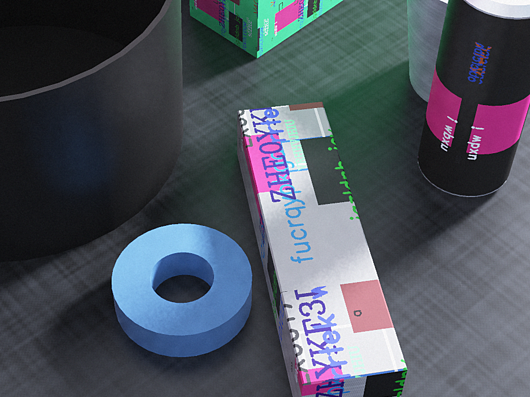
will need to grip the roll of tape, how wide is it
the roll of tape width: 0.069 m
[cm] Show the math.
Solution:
Real span = 6.9 cm (as stated)
Answer: 6.9 cm
